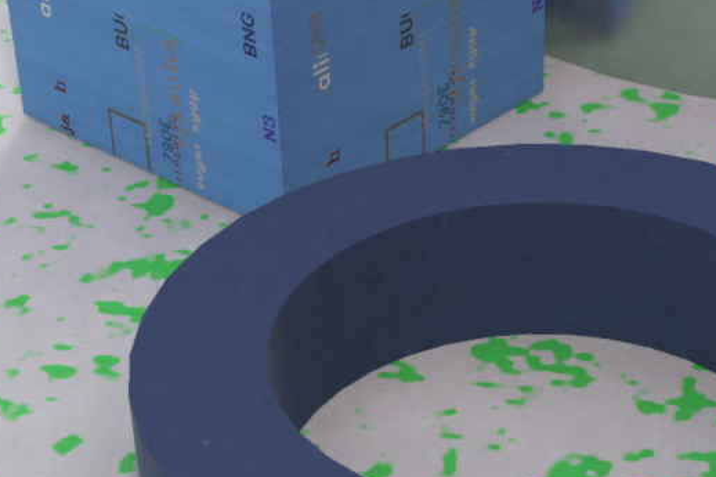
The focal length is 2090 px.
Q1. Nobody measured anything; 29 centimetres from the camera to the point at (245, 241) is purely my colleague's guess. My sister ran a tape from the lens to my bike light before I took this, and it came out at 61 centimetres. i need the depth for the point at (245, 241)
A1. Around 31 centimetres.

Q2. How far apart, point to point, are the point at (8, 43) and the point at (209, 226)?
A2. Around 9 centimetres.

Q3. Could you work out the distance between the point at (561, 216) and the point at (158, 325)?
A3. Around 7 centimetres.

